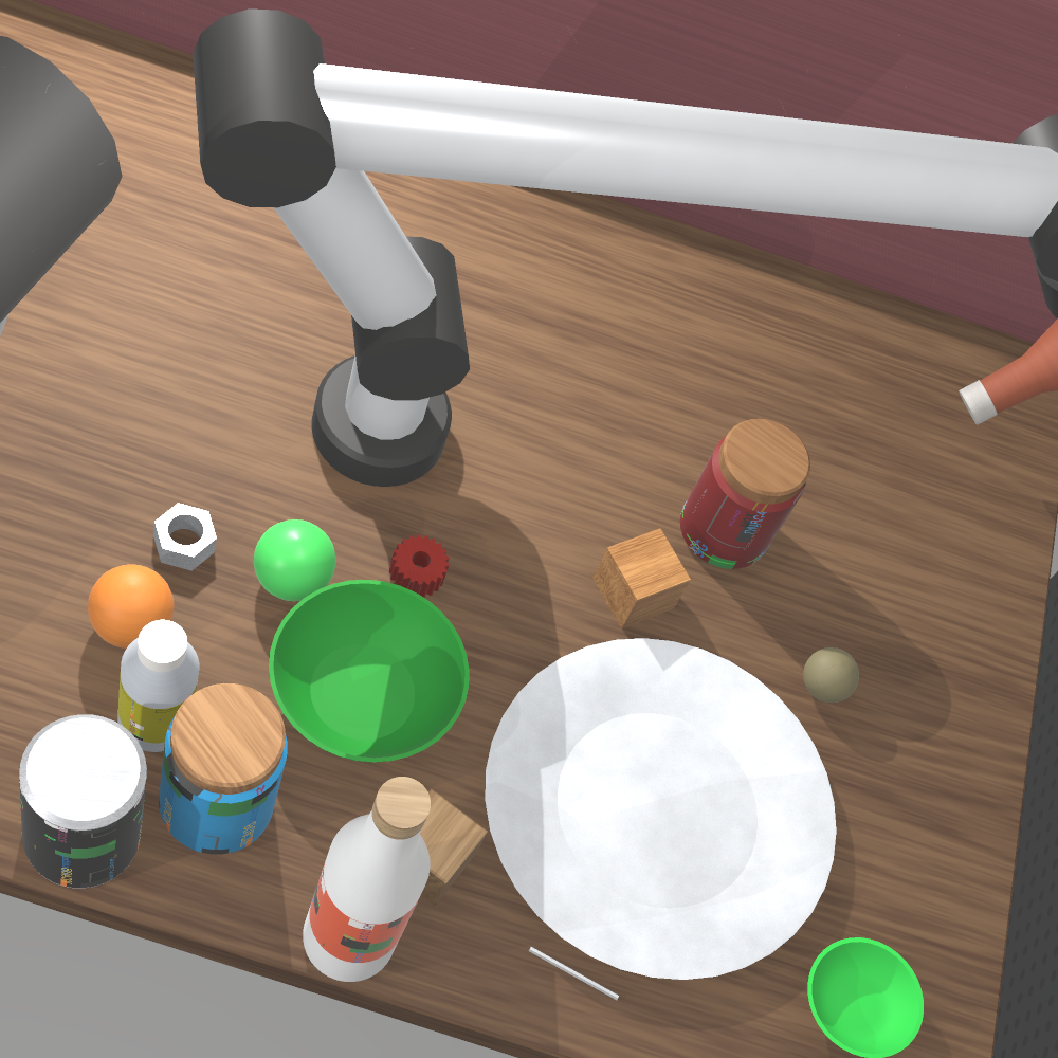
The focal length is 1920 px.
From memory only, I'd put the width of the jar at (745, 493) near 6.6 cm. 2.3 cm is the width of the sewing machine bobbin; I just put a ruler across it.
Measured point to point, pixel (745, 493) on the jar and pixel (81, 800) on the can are 50.5 cm apart.
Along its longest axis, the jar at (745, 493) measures 12.1 cm.
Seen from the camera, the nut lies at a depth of 134.9 cm.
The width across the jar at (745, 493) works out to 6.8 cm.
